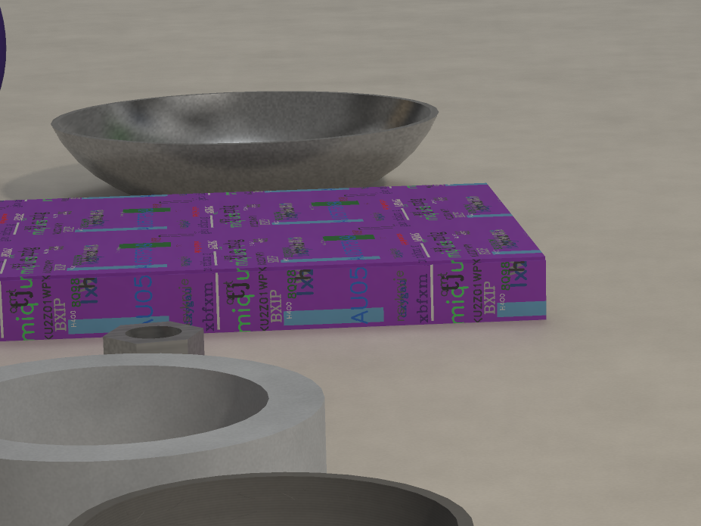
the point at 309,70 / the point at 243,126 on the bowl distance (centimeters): 38.7
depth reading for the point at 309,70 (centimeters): 145.2
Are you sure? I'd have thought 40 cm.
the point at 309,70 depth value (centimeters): 145.2
